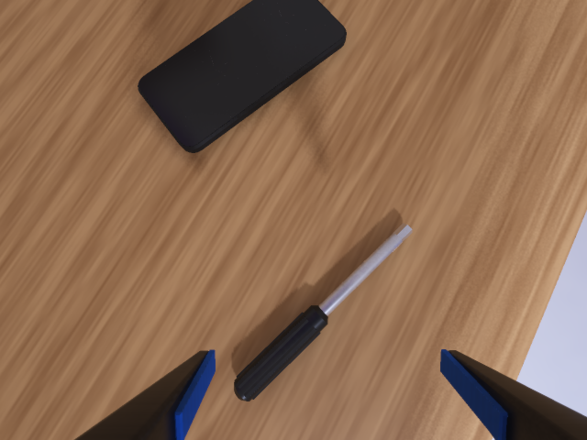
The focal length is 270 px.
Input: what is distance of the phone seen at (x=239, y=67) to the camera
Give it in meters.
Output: 0.199
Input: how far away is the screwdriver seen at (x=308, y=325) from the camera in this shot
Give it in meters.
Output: 0.161
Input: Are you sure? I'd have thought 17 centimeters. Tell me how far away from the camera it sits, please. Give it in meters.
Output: 0.161
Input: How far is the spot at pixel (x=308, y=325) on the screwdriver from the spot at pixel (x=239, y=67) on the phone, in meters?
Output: 0.184
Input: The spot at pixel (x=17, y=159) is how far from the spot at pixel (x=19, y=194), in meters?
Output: 0.027
